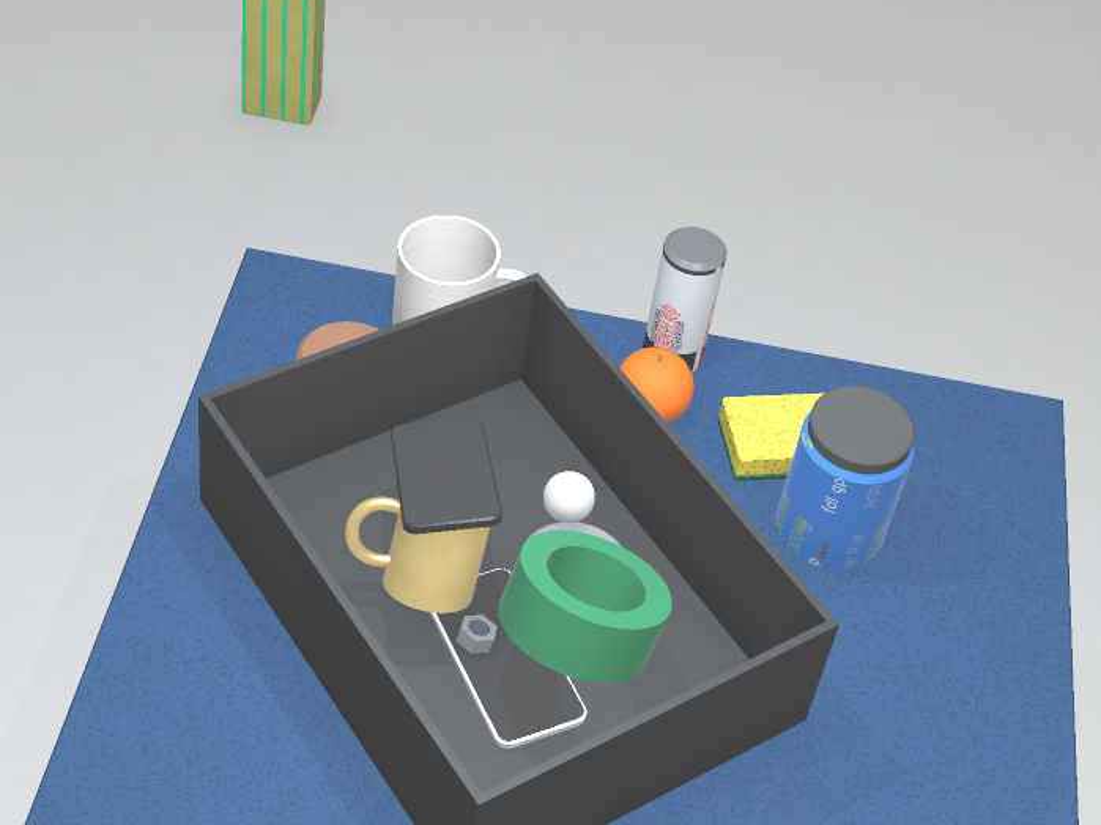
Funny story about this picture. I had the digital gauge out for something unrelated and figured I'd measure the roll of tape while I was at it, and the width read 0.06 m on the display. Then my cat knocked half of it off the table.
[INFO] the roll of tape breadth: 0.06 m
